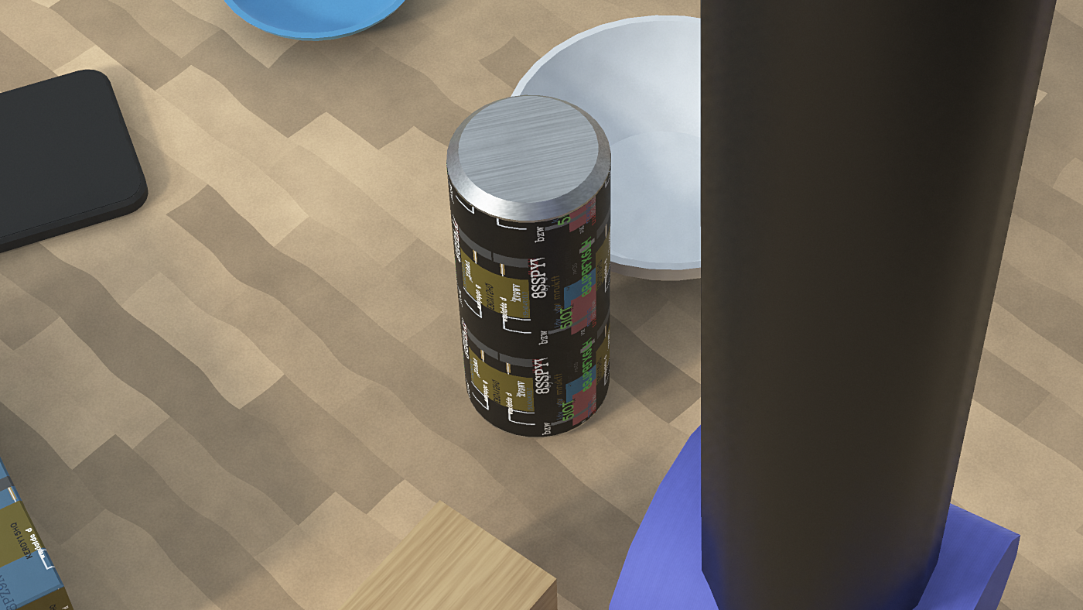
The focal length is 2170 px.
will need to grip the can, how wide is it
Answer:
2 inches
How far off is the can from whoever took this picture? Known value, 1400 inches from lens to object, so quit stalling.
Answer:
1400 inches can't be right. It looks like about 27.5 inches.
